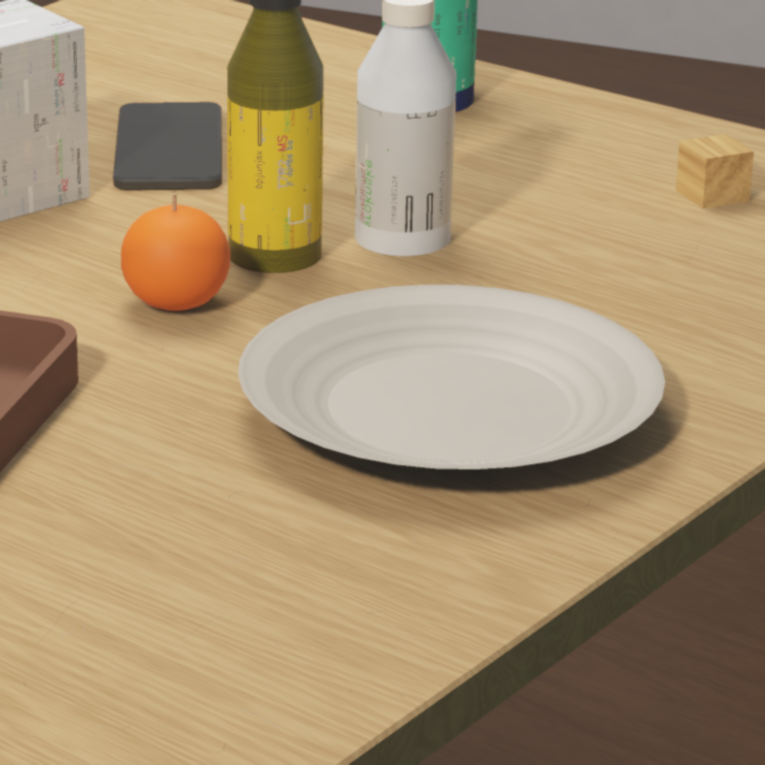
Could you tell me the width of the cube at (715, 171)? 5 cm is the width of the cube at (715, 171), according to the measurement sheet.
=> 5 cm.
